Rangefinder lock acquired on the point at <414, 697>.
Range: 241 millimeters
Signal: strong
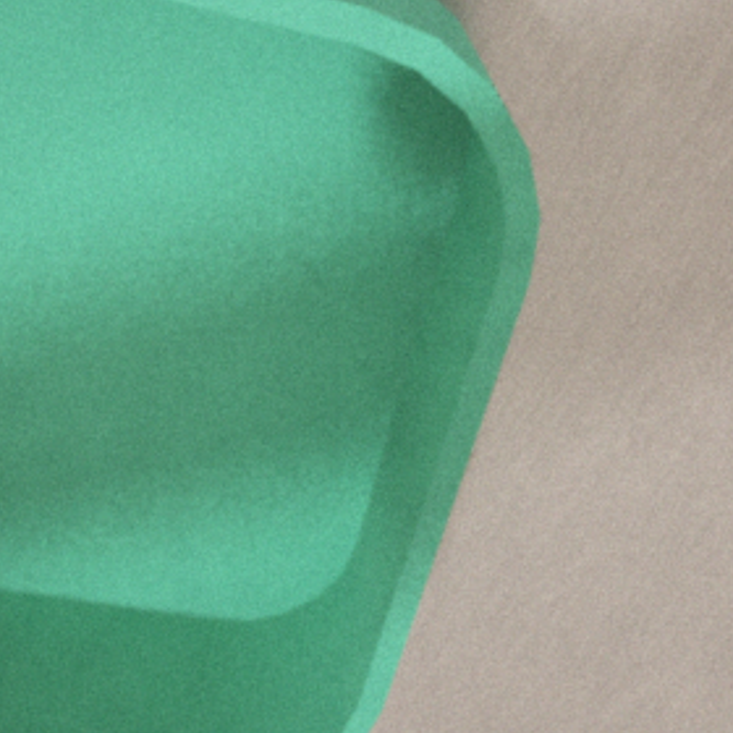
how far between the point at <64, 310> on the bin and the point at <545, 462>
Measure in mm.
~102 millimeters

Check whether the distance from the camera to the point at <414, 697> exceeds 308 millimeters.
no

